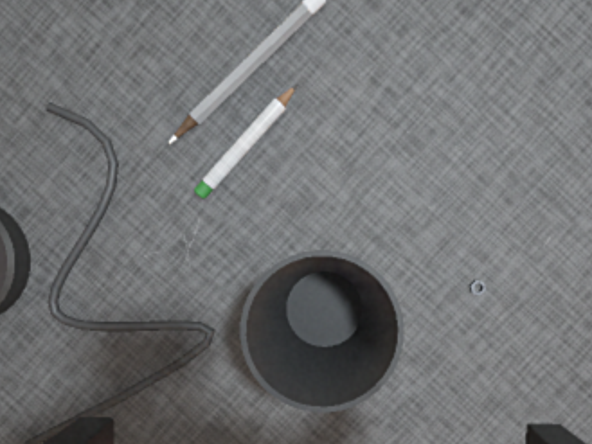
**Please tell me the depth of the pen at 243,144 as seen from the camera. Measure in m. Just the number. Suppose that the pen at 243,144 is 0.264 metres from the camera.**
0.264

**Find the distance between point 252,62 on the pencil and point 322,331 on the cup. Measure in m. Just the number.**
0.156

